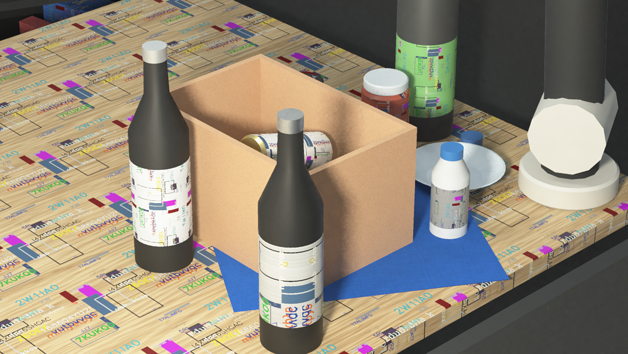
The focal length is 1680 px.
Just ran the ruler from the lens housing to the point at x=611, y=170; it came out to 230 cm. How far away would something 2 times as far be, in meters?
It works out to 4.6 m.
